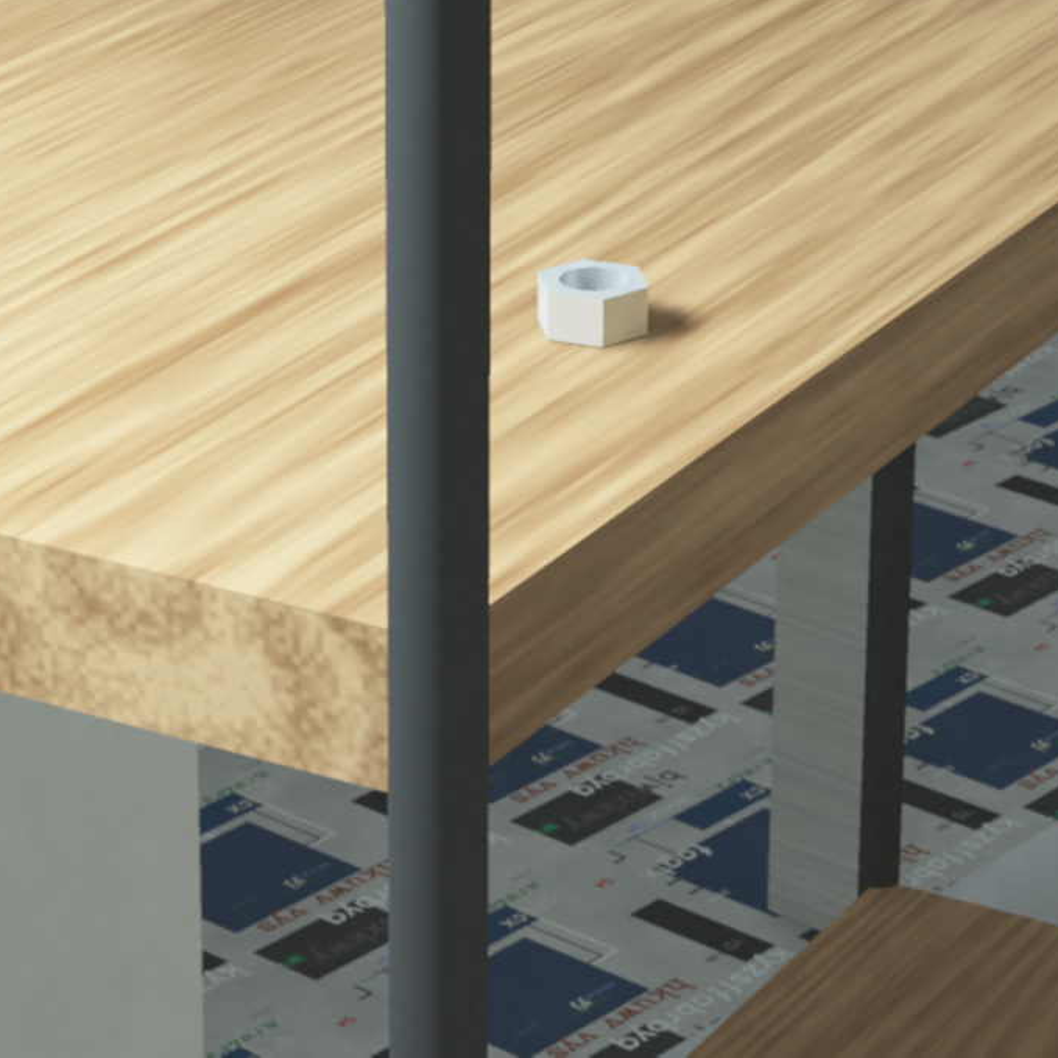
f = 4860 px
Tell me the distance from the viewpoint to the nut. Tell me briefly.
Its depth is about 0.46 metres.
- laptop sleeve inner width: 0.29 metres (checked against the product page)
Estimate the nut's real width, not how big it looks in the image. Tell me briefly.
Something like 0.01 metres.
